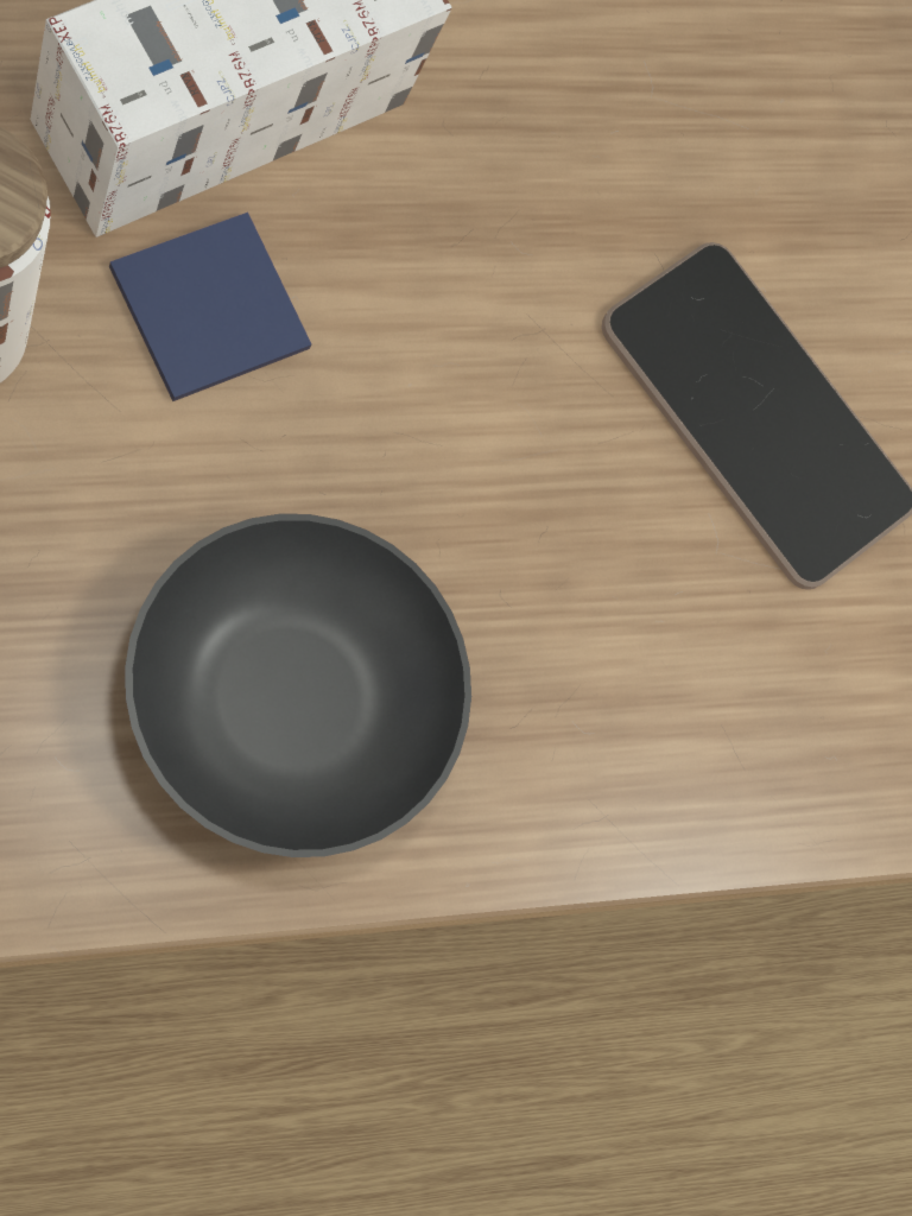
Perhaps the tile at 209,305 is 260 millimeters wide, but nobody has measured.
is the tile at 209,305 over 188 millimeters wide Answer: no
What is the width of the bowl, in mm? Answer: Around 144 millimeters across.
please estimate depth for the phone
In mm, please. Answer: It's about 1050 millimeters away.
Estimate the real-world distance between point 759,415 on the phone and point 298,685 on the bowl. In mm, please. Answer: Approximately 253 millimeters.
